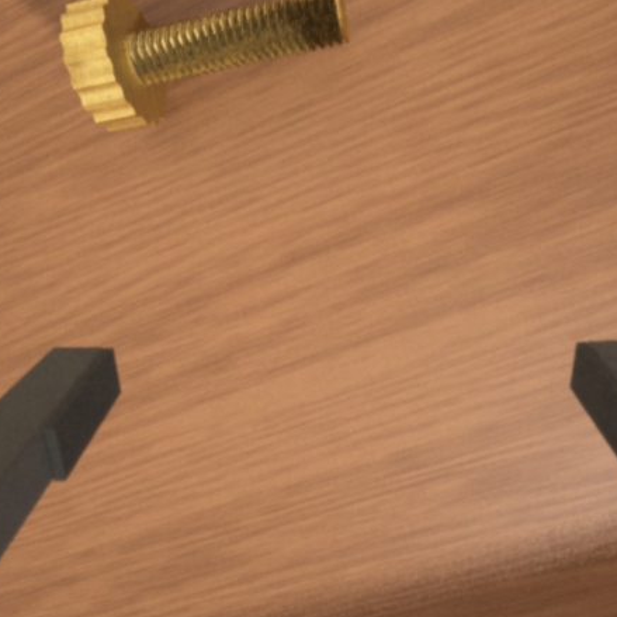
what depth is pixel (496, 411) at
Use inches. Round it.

approximately 10 inches

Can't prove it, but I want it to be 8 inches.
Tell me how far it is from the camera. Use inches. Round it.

approximately 10 inches

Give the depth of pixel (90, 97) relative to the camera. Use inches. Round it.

approximately 9 inches

